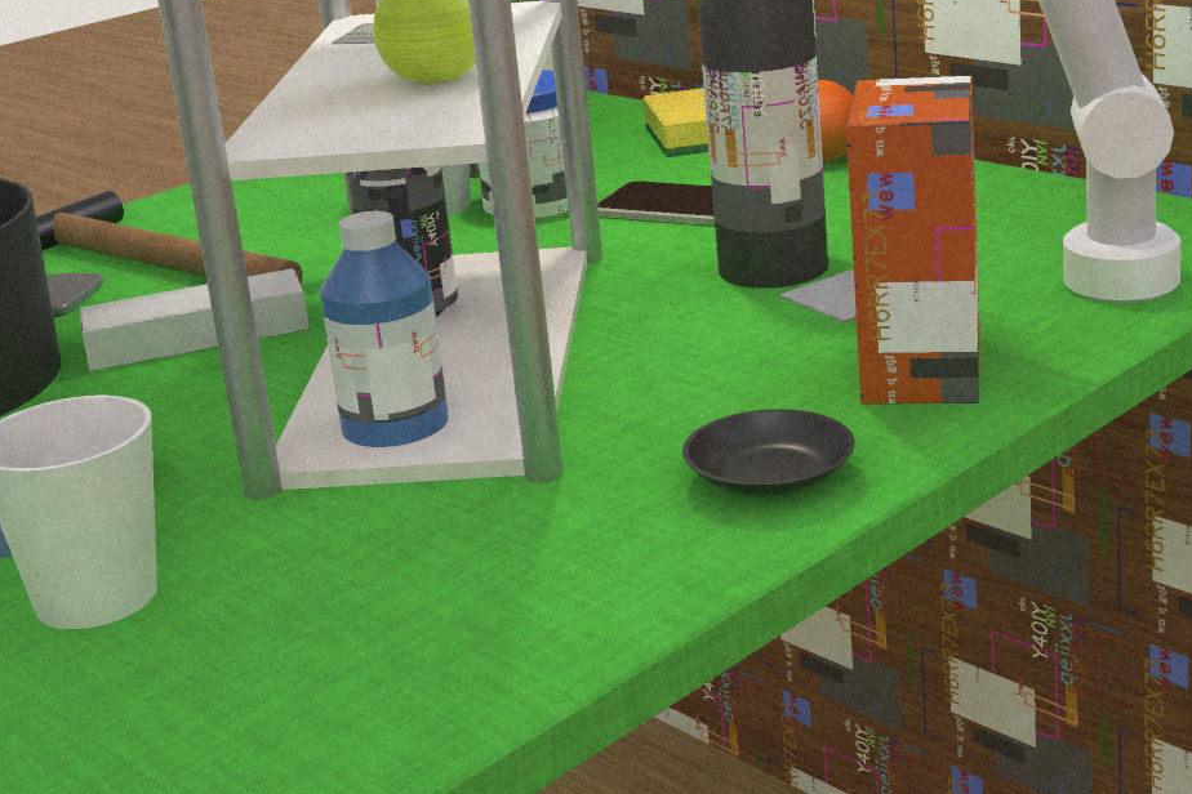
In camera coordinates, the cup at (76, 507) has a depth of 0.9 m.
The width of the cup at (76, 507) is 0.07 m.
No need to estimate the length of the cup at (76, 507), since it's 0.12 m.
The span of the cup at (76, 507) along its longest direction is 0.12 m.
